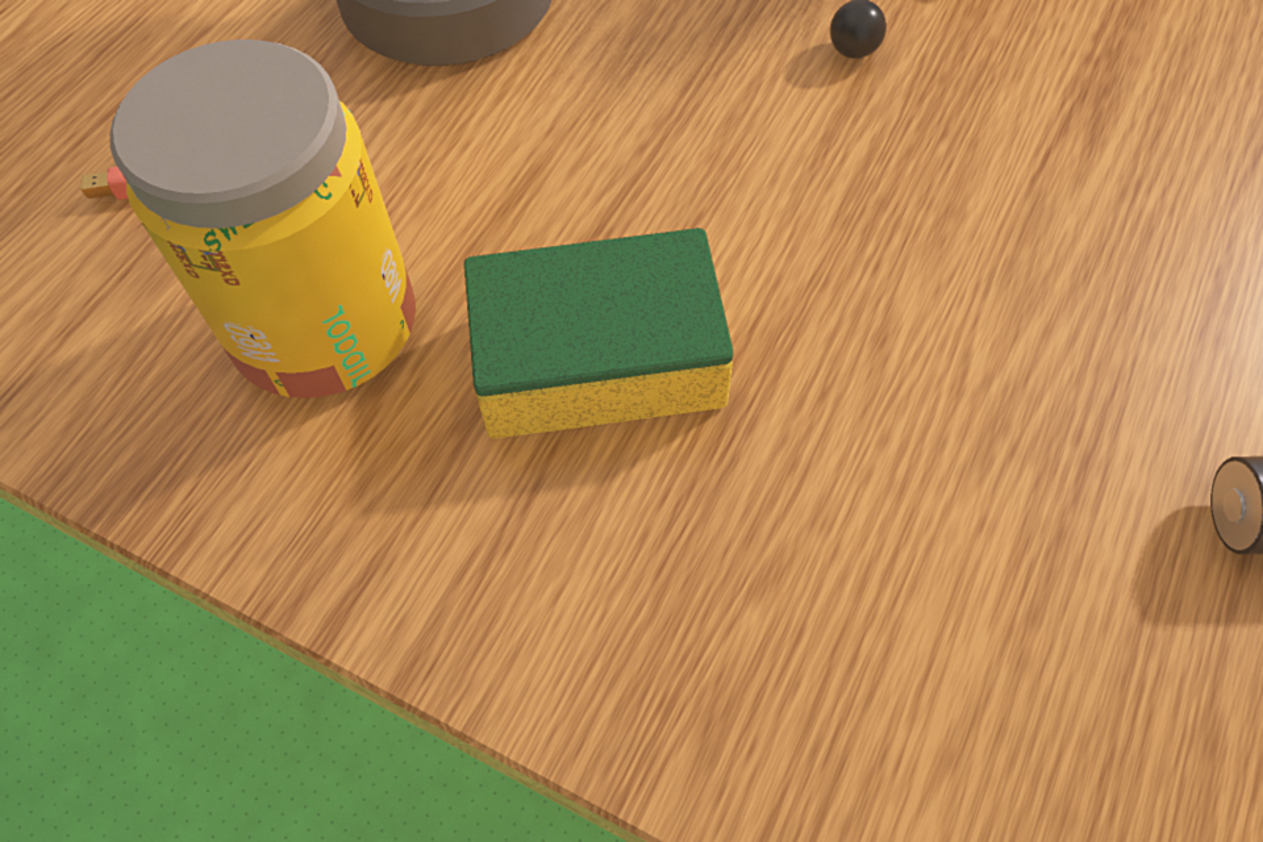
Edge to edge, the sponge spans 9 cm.
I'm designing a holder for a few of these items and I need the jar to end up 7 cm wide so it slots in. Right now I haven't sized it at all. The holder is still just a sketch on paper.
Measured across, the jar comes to 7.2 cm.
